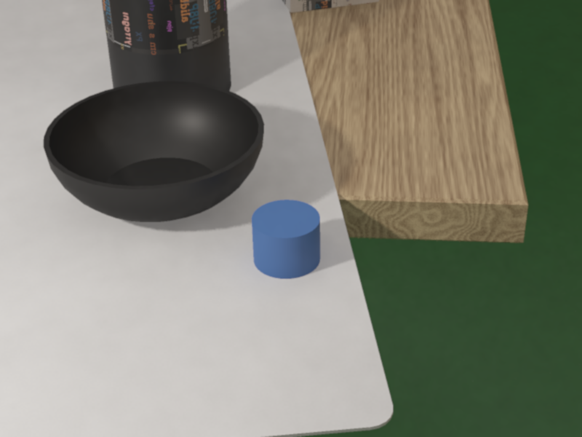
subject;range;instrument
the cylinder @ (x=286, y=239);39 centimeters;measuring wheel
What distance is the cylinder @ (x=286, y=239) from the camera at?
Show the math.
Depth ~ 39.0 cm (from the question)
Answer: 39.0 cm
